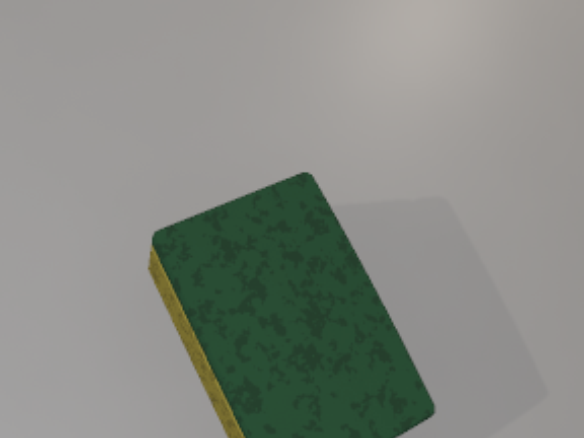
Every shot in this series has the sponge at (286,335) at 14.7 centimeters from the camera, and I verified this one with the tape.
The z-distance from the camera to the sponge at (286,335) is 14.7 centimeters.
